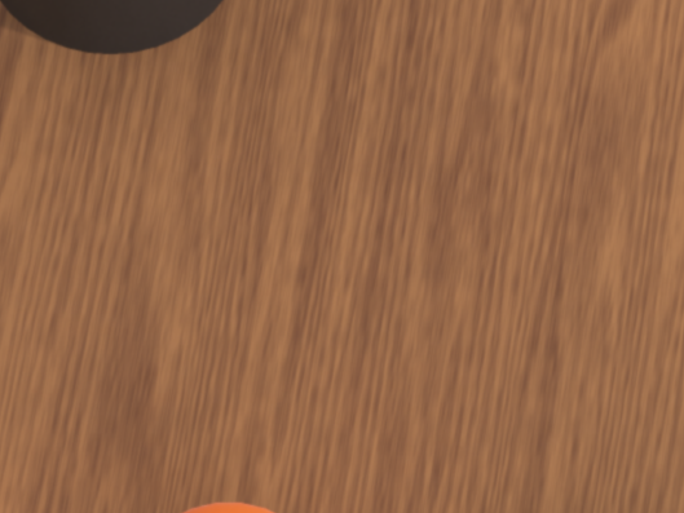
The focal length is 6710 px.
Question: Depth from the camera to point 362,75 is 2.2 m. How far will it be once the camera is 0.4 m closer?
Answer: 1.8 m

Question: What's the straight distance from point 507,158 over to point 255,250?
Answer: 0.09 m

